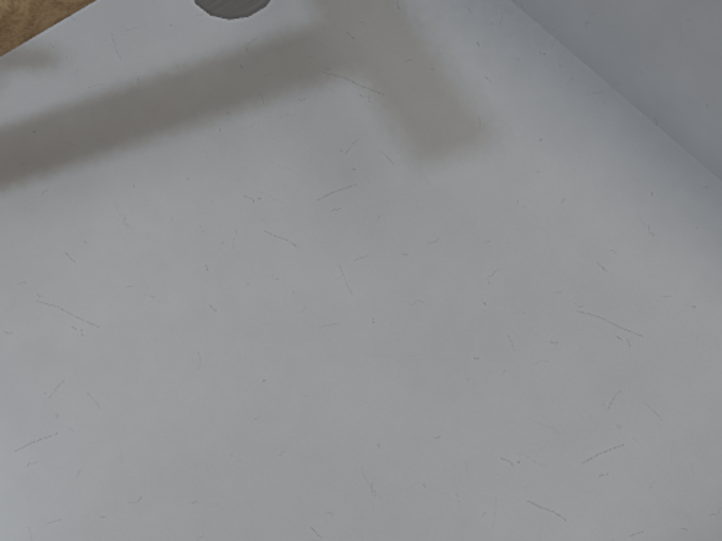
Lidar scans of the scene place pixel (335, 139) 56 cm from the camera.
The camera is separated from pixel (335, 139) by 56 cm.
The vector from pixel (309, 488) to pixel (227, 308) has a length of 9.2 cm.
